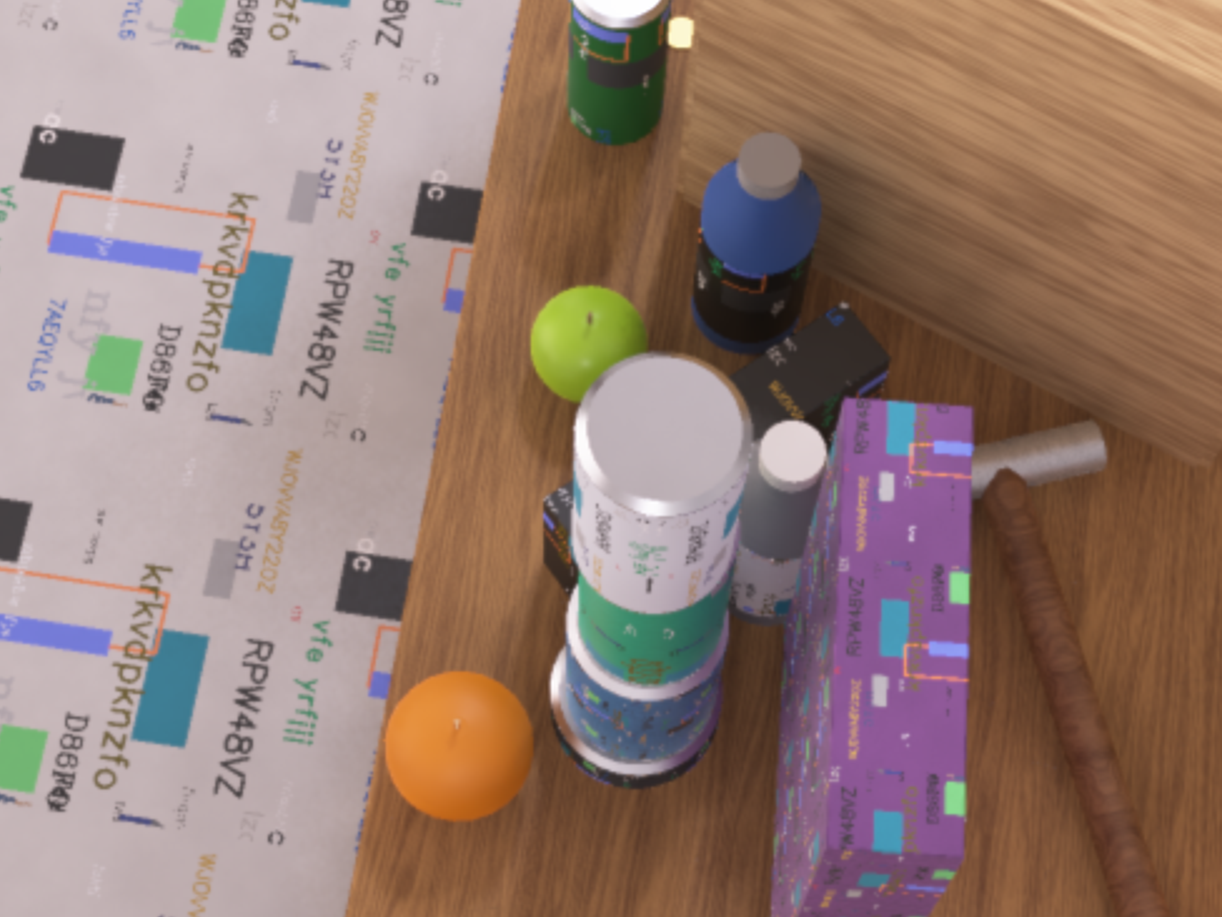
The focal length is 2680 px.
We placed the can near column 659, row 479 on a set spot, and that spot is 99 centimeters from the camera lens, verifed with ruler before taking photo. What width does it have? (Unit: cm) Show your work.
Distance = 99.0 cm (given)
Endpoints: (574, 482), (744, 482)
Size in pixels = 744 - 574 = 170 px
Real size = distance * size in pixels / focal length = 99.0 * 170 / 2680 = 6.3 cm
